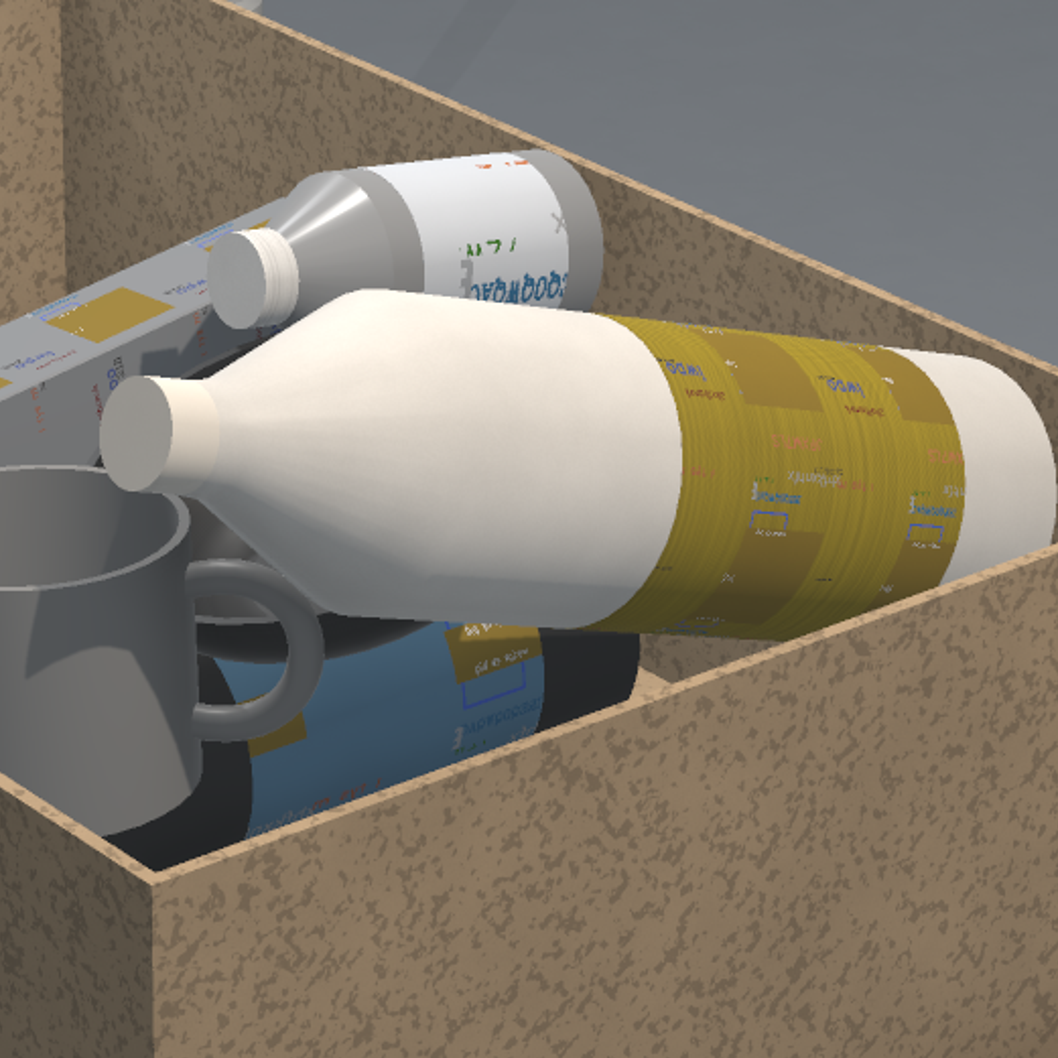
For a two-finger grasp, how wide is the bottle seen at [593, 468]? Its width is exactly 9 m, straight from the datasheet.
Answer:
That 9 m doesn't fit this picture. I'd estimate 9 cm.
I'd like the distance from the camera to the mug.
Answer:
136 cm
